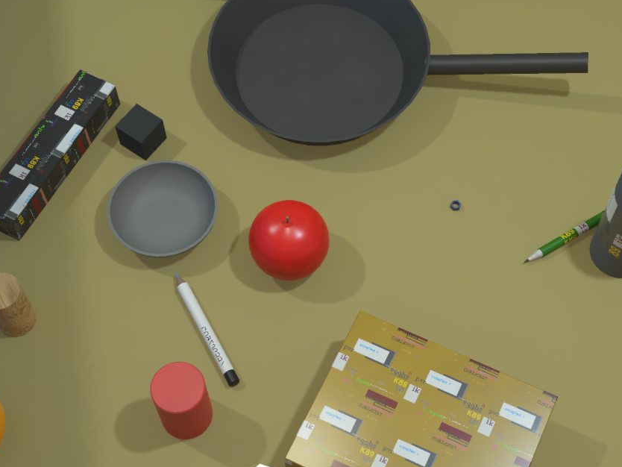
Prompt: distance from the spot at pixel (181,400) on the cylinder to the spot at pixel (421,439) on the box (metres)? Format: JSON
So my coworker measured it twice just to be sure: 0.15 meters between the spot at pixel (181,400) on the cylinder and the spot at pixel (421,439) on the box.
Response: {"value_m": 0.15}

